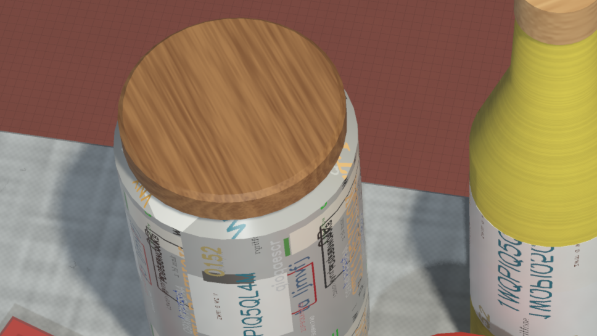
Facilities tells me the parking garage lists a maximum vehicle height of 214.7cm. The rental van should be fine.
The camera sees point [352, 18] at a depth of 218.5cm.
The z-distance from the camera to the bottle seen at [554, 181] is 88.5cm.
